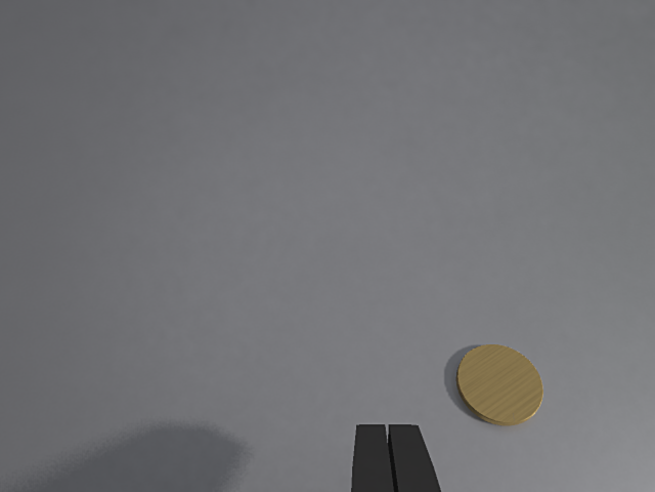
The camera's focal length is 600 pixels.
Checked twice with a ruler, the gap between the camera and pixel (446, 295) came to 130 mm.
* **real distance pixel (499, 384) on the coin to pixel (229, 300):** 57 mm
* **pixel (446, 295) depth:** 130 mm
